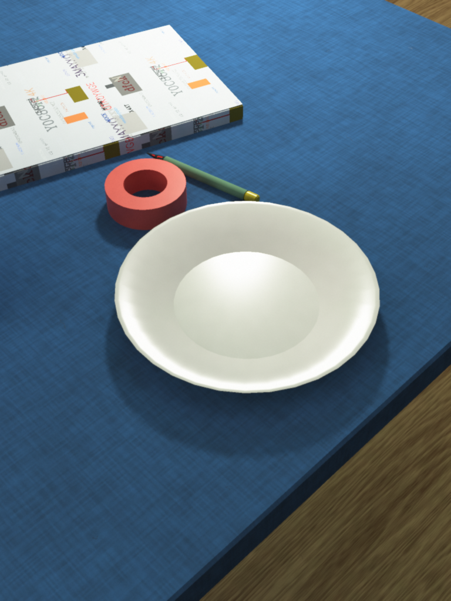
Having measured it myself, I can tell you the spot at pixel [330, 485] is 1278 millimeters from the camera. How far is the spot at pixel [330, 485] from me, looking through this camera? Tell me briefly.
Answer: Based on your figure, 1278 millimeters.
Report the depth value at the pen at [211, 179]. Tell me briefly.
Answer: 612 millimeters from the camera.
